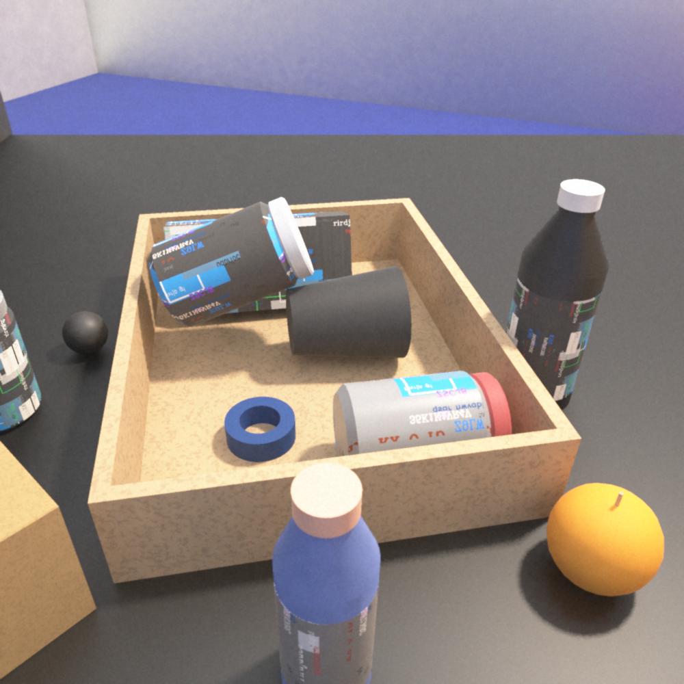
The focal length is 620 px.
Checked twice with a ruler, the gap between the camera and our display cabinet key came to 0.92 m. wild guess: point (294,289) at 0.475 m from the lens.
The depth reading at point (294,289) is 0.544 m.
